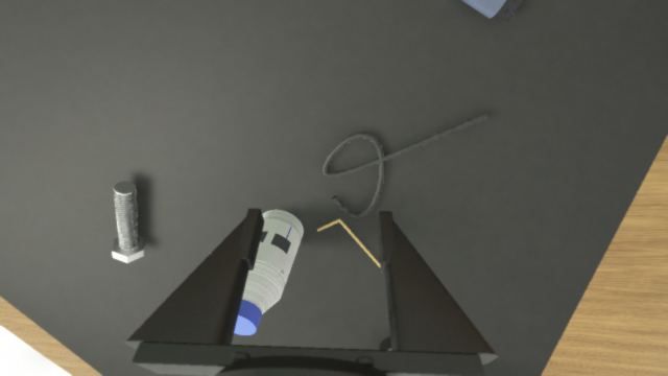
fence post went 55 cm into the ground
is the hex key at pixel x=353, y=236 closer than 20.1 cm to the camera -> no
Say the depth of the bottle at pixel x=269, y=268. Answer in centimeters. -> 24.8
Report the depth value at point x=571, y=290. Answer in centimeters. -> 30.2
